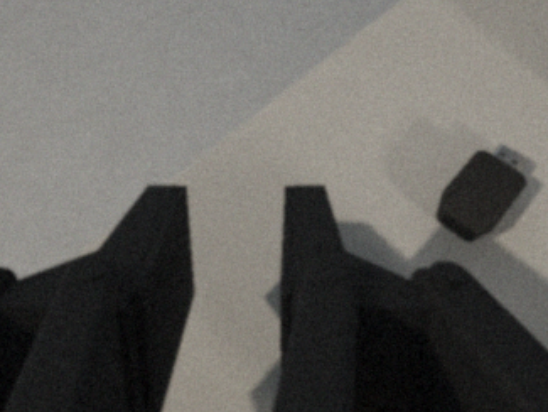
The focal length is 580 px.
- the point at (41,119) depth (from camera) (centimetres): 107.4
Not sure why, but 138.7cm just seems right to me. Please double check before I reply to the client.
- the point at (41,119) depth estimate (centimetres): 107.4
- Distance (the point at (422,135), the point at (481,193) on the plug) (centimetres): 2.7
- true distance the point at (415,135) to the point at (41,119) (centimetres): 103.5
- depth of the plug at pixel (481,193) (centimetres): 14.3
